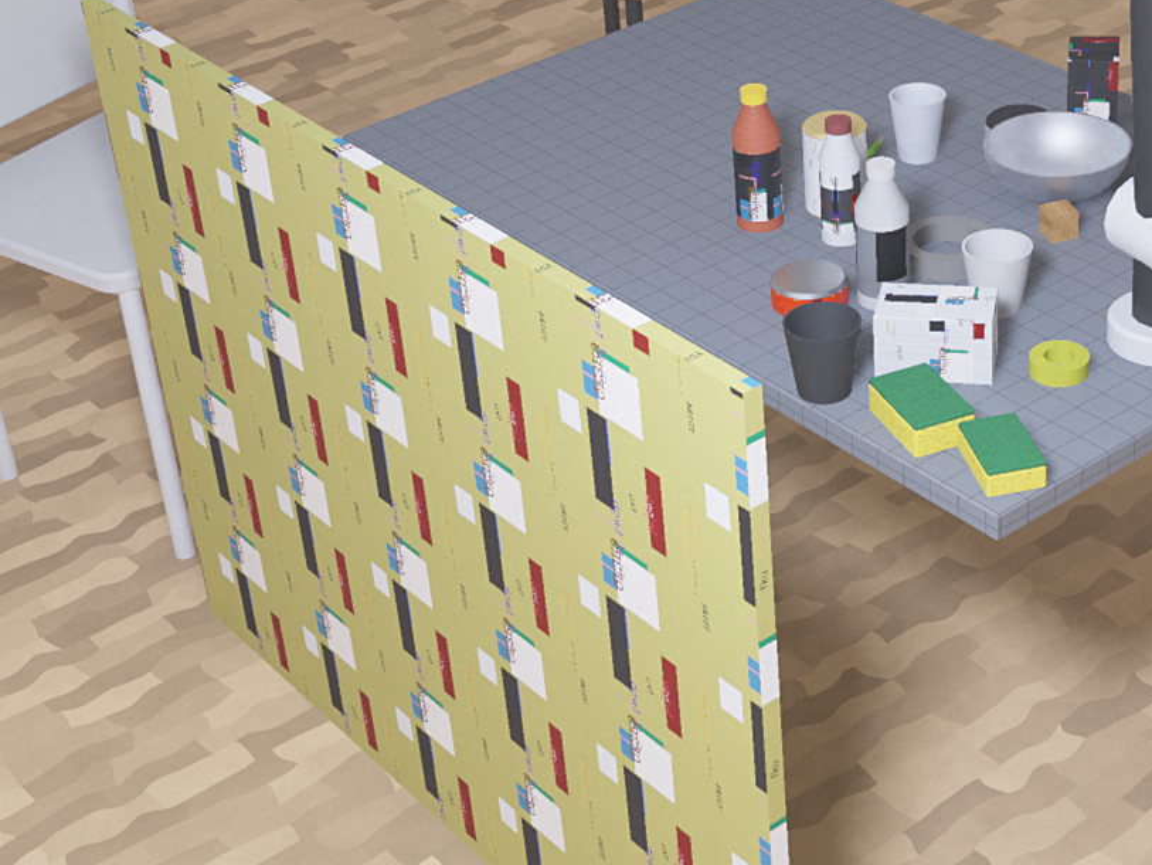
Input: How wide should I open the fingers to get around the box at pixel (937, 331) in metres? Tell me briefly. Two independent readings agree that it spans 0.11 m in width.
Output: 0.11 m
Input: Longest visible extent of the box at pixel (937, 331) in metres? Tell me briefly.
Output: 0.16 m.
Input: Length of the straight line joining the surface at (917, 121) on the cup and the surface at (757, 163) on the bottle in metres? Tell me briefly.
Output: It comes to 0.31 m.
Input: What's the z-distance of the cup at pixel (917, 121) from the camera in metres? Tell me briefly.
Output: The depth is 3.55 m.
